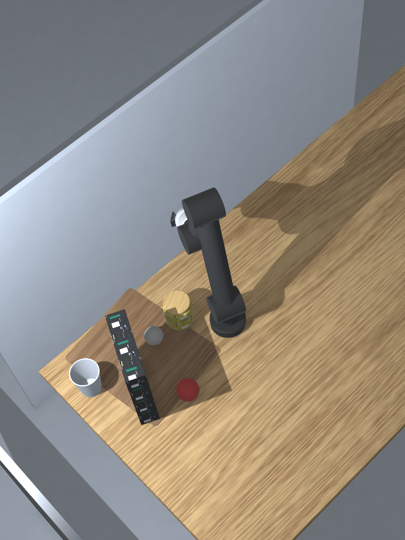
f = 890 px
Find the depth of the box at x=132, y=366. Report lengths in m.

2.28 m.

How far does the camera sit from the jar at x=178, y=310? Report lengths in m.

2.57 m.

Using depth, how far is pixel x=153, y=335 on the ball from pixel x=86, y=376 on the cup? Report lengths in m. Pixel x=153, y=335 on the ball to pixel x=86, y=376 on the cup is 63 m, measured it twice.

About 0.23 m, going by the photo. Is 63 m a typo?

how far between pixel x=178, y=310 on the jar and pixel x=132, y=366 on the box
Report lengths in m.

0.34 m.

